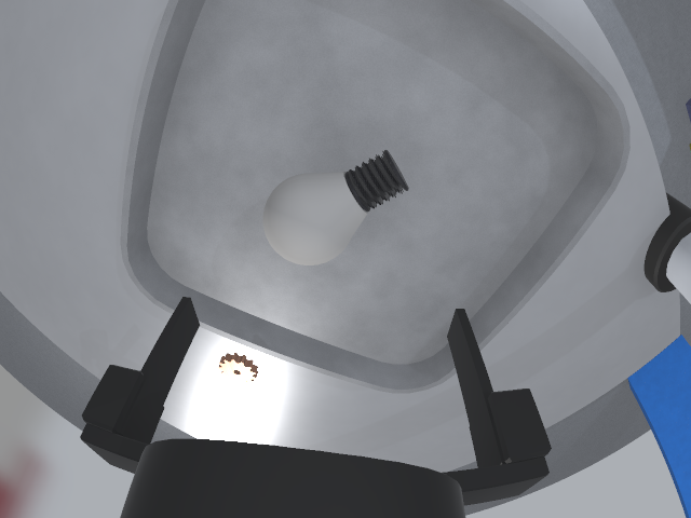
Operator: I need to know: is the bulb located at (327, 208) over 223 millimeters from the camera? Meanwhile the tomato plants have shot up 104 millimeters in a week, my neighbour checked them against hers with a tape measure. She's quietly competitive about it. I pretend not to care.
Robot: no
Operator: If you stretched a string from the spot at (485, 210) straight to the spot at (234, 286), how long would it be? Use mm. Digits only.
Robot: 196
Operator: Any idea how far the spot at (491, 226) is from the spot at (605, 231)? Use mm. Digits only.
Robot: 113
